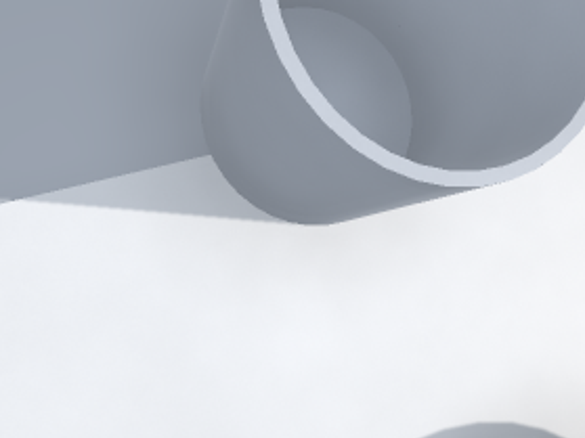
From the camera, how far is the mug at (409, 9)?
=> 181 mm
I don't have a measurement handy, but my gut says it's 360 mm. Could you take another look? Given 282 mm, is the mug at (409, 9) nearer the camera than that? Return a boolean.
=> True
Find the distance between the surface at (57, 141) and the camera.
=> 182 mm
